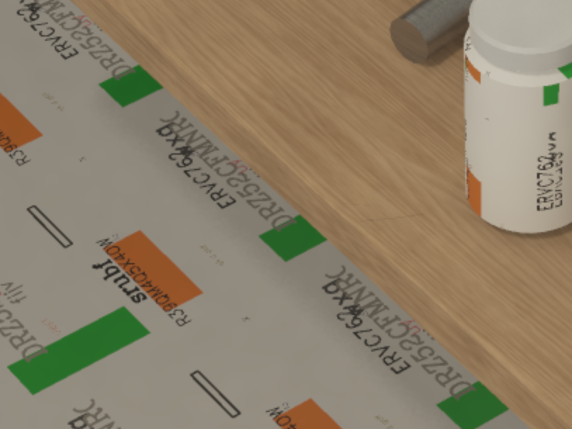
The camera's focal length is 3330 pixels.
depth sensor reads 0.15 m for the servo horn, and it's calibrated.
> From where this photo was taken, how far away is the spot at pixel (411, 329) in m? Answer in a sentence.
The depth of the spot at pixel (411, 329) is 2.7 m.
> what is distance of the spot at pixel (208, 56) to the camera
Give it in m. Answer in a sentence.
Along the camera's viewing axis, the spot at pixel (208, 56) is 1.7 m out.
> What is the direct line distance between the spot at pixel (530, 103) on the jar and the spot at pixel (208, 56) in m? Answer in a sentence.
A straight line from the spot at pixel (530, 103) on the jar to the spot at pixel (208, 56) would be 0.2 m long.
